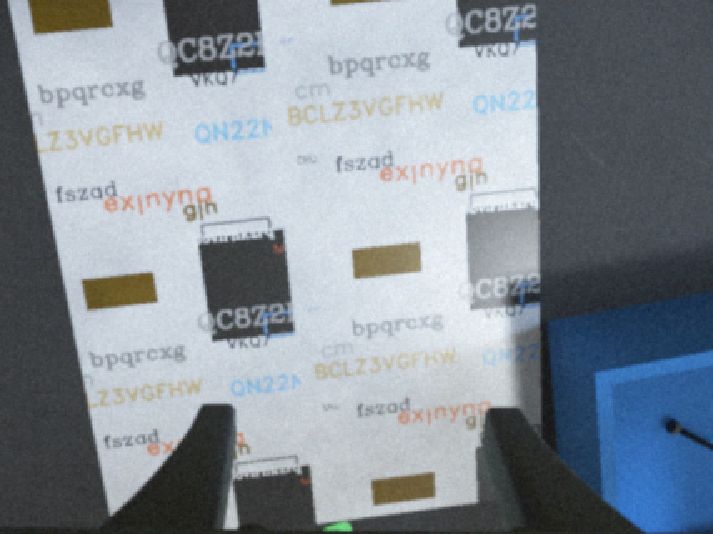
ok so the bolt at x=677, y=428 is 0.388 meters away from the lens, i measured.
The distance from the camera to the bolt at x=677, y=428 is 0.388 meters.
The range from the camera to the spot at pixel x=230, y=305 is 0.35 meters.
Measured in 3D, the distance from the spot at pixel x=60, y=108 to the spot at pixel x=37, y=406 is 0.136 meters.
